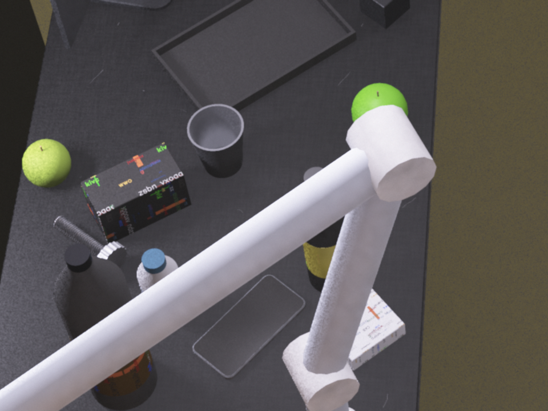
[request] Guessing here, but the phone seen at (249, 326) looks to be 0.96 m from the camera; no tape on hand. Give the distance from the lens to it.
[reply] 2.46 m, roughly.
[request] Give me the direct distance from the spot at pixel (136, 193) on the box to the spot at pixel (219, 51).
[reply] 0.31 m
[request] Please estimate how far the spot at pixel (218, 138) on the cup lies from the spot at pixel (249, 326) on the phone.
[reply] 0.3 m or so.
